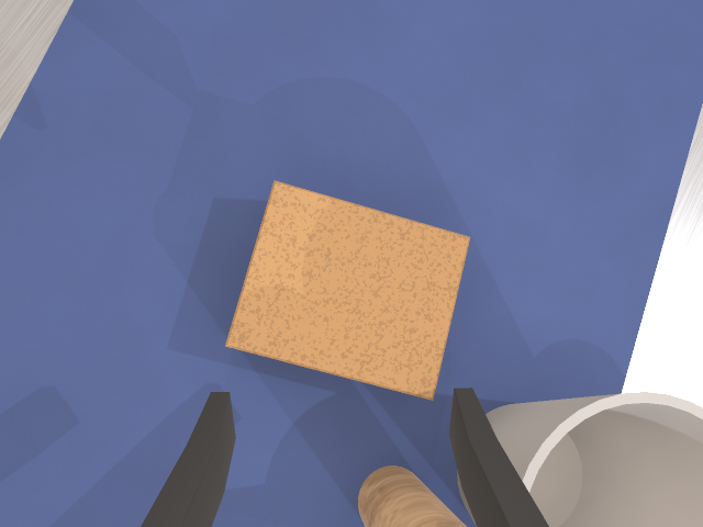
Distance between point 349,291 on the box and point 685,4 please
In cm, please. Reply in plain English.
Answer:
Point 349,291 on the box and point 685,4 are 22.9 centimetres apart.
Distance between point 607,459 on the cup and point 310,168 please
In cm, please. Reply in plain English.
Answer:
The straight-line distance between point 607,459 on the cup and point 310,168 is 16.8 centimetres.
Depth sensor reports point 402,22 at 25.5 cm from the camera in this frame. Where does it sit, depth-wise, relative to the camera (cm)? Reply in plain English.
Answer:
Point 402,22 sits 25.5 centimetres from the camera.
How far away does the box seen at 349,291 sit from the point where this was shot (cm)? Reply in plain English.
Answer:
The depth of the box seen at 349,291 is 20.2 centimetres.
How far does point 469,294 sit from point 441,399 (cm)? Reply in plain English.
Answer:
The straight-line distance between point 441,399 and point 469,294 is 4.6 centimetres.
